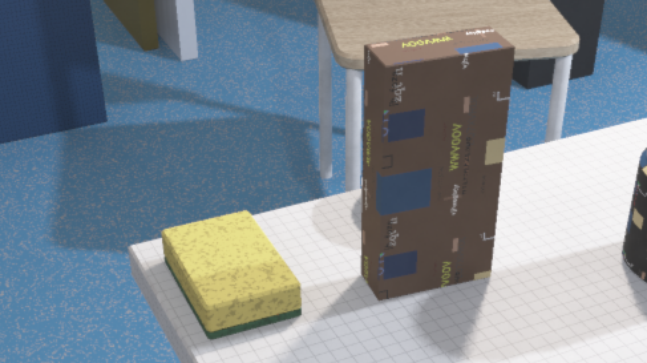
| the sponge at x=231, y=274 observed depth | 731 millimetres. |
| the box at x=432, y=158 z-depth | 695 millimetres. |
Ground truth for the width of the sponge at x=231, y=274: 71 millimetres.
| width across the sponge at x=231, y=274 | 71 millimetres. |
